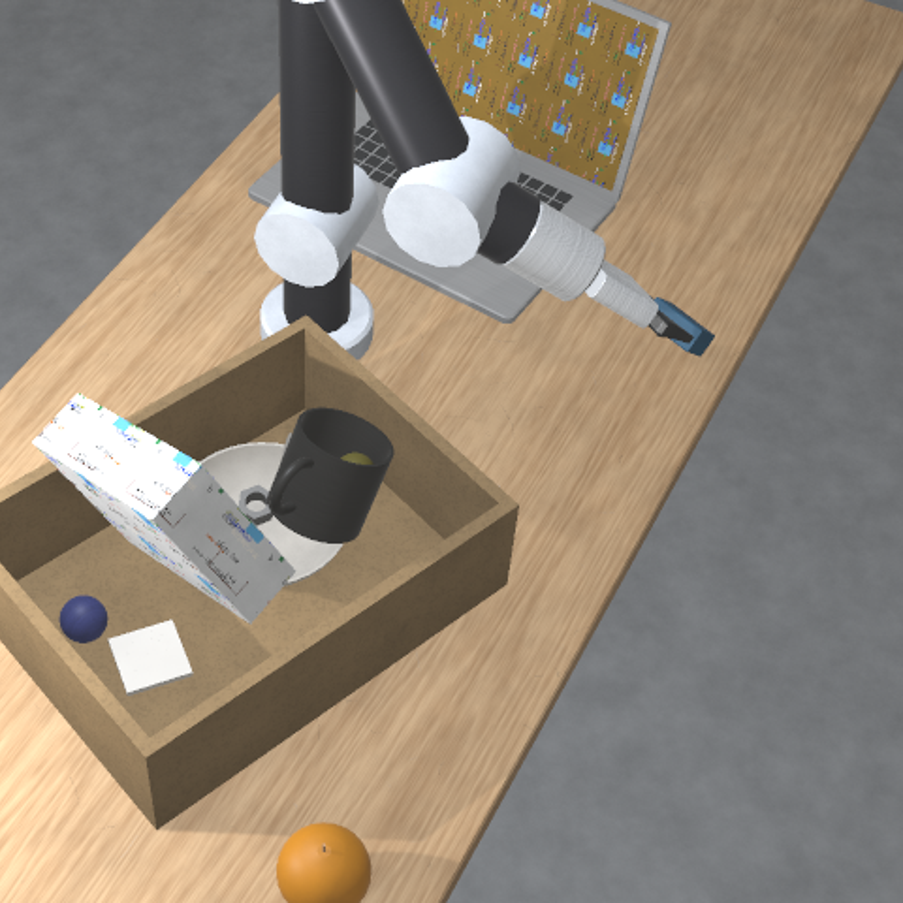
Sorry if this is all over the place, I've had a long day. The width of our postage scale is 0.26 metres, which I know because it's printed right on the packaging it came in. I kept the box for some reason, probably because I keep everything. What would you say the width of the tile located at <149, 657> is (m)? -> ~0.06 metres.
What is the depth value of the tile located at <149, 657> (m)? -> ~1.49 metres.
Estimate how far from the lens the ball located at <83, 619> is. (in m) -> ~1.48 metres.
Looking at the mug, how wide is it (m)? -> ~0.09 metres.
